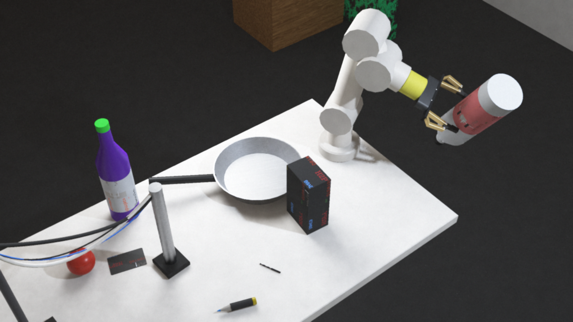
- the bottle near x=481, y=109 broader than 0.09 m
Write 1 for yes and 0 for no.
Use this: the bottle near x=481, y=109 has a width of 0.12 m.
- 1
